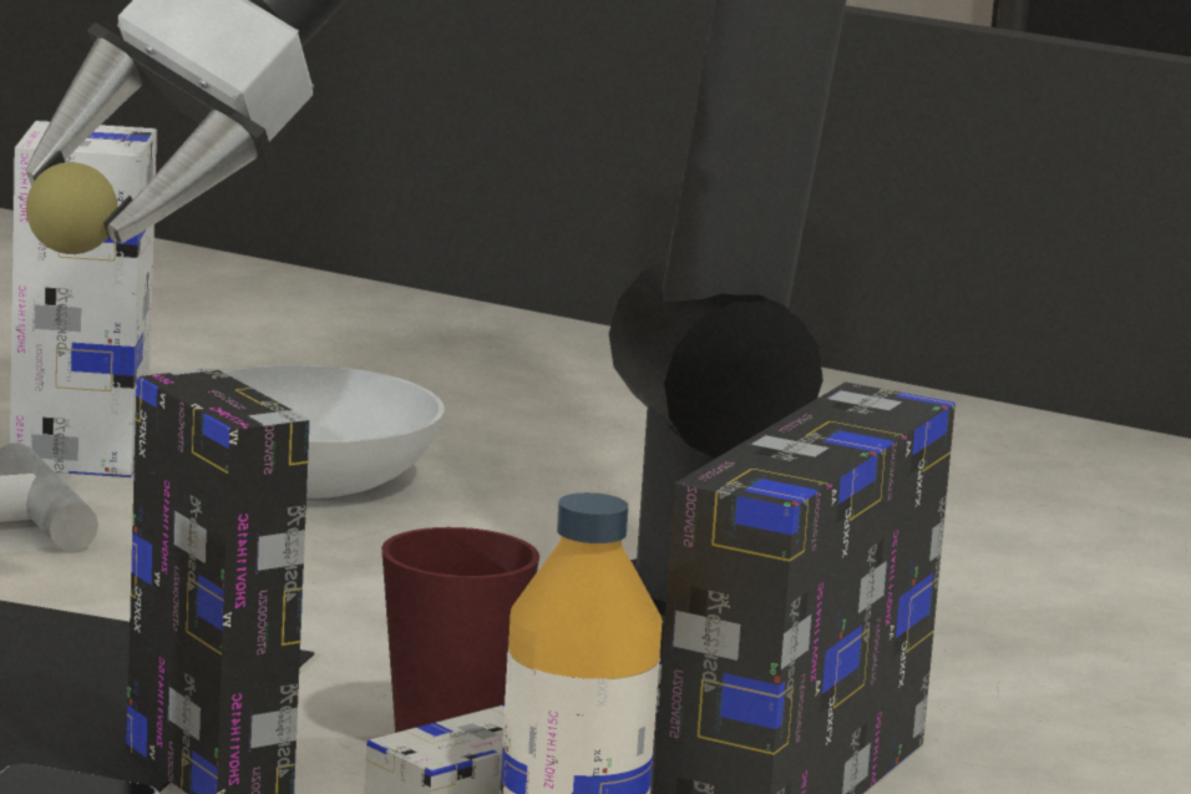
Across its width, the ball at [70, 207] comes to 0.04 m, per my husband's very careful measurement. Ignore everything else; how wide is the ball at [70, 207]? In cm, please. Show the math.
Real size ≈ 4.0 cm, as given
Answer: 4.0 cm
